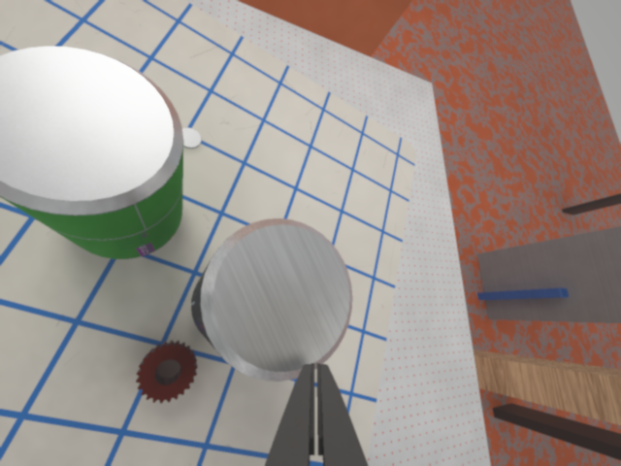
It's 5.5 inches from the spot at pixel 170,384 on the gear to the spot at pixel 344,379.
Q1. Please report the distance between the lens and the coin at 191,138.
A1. About 9.3 inches.

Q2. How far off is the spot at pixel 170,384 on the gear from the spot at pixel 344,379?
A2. 5.5 inches.

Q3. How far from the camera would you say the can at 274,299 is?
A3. About 4.3 inches.

